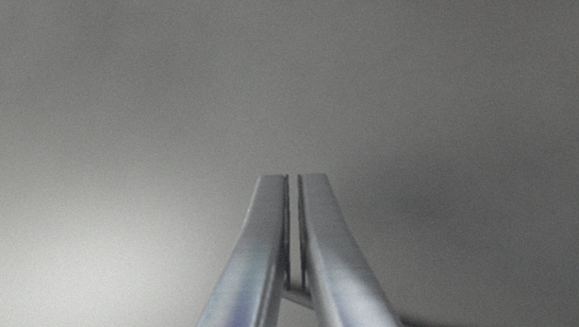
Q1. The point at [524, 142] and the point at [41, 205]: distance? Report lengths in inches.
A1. 9.5 in

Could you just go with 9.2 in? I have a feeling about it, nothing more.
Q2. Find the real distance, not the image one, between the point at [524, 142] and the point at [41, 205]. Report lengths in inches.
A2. 9.5 in

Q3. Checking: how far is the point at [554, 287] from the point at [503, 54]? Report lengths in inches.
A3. 3.5 in

